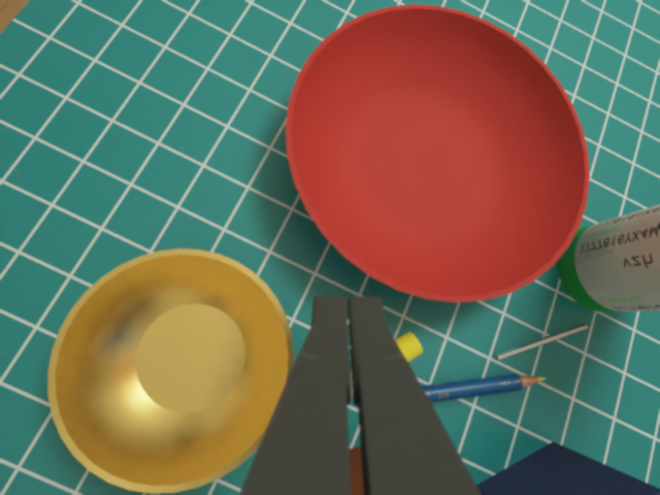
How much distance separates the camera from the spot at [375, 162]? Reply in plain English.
Estimated at 23.3 cm.
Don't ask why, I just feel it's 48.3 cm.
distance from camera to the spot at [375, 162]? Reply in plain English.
Roughly 23.3 cm.
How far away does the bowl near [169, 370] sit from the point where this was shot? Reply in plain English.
Somewhere near 19 cm.
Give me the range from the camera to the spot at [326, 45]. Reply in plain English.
I'd estimate 20.4 cm.
